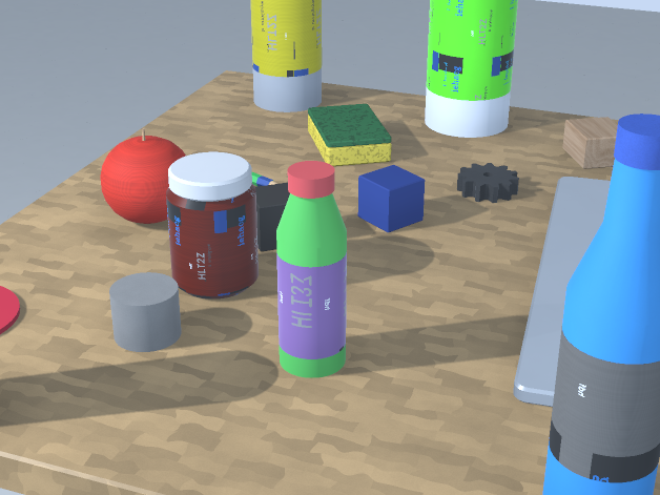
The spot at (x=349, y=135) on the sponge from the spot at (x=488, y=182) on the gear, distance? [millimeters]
153
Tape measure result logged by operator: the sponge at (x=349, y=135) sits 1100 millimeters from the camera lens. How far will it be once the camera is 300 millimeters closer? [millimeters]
800
